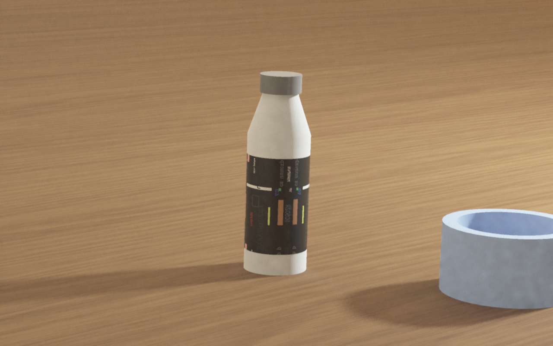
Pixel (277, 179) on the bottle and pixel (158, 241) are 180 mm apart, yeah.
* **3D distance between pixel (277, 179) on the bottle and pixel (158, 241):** 180 mm
